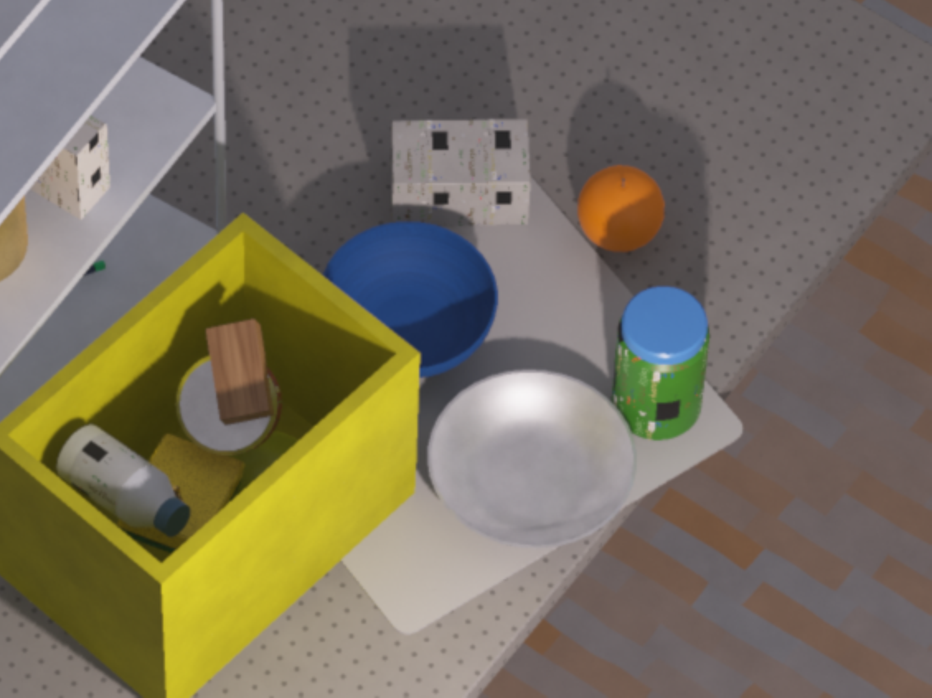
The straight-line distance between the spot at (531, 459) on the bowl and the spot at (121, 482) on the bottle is 0.41 m.
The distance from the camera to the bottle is 4.36 m.
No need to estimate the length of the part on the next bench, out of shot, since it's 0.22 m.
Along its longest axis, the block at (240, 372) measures 0.08 m.
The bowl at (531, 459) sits 4.57 m from the camera.
